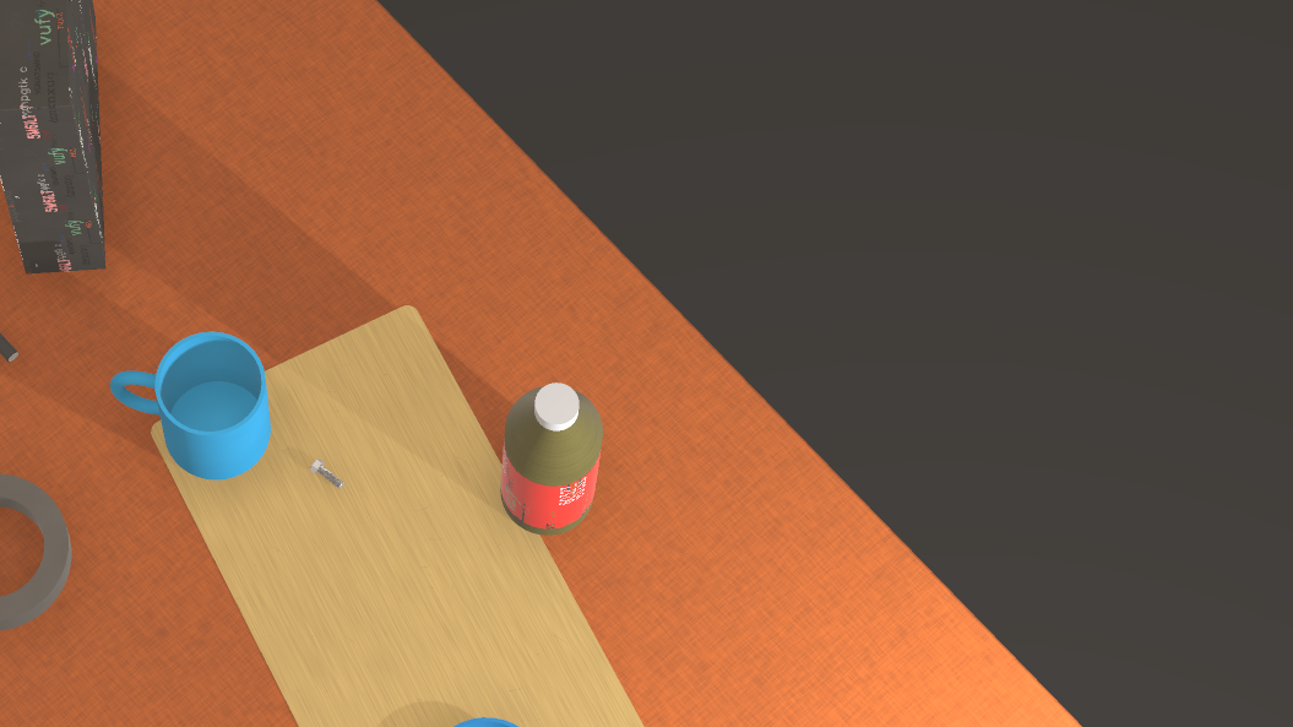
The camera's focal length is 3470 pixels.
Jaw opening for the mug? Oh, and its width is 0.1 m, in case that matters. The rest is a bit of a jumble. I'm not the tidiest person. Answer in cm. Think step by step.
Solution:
Actual size ≈ 10.0 cm (your figure)
Answer: 10.0 cm
